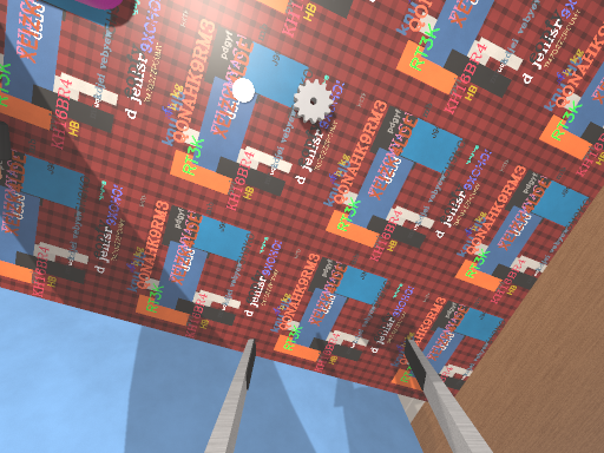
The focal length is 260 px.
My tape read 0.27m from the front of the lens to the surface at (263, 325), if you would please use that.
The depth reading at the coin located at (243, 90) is 0.2m.
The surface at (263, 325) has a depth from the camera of 0.27m.
